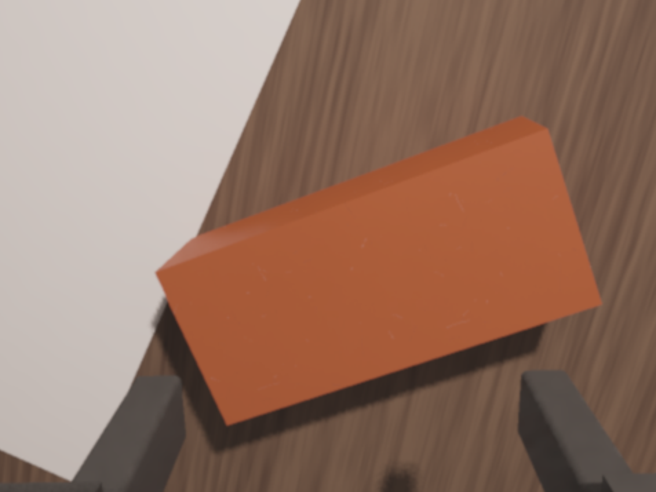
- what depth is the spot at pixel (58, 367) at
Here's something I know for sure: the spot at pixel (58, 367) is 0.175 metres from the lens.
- 0.175 metres
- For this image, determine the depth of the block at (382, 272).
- roughly 0.133 metres
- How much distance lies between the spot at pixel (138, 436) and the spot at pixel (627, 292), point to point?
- roughly 0.119 metres
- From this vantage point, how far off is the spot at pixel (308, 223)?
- roughly 0.132 metres
